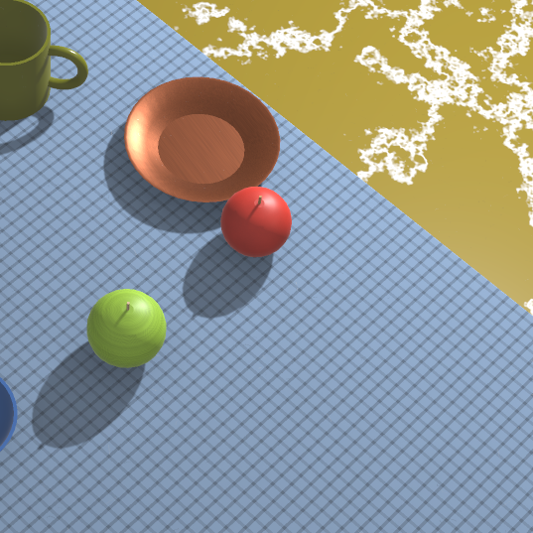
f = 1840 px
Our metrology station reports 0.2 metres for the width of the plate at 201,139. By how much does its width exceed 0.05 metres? It works out to 0.15 metres.
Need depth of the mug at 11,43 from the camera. 2.42 metres.
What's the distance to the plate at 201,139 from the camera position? That's 2.39 metres.
